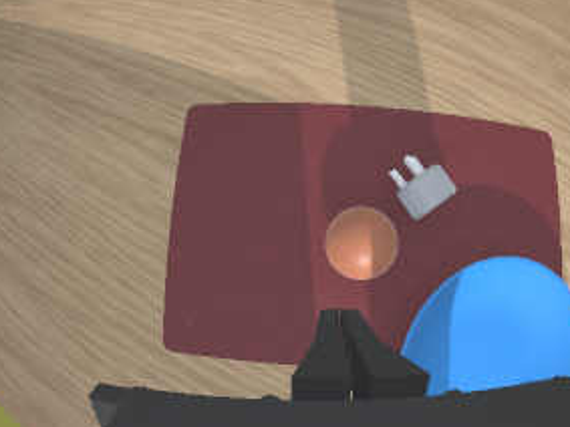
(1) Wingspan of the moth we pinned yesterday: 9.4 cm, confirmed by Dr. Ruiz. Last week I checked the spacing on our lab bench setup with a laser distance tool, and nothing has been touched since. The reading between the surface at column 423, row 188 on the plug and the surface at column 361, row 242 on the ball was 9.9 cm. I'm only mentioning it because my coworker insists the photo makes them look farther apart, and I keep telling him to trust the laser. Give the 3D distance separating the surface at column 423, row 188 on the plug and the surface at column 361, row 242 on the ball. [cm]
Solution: 9.9 cm.
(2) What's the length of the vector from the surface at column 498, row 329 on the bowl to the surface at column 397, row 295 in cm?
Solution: Roughly 13.5 cm.
